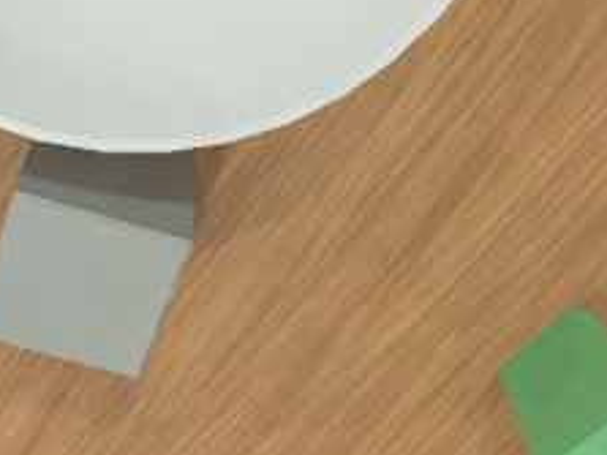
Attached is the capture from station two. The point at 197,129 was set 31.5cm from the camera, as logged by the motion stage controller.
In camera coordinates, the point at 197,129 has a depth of 31.5cm.
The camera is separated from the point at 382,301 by 44.1cm.
